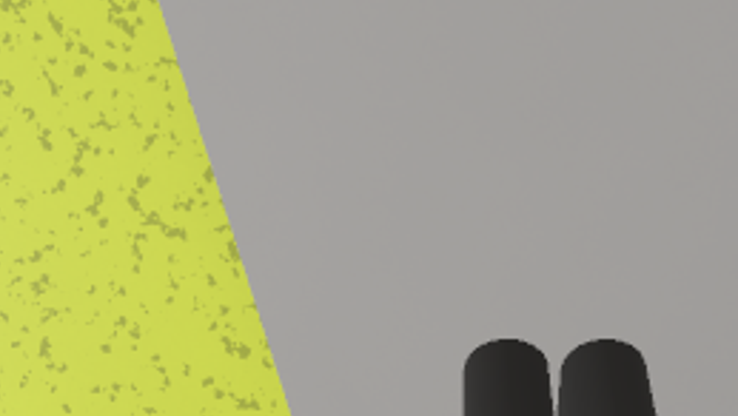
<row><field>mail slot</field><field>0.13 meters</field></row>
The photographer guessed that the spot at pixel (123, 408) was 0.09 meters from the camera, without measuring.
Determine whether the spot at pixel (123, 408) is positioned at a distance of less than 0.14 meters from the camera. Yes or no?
No.
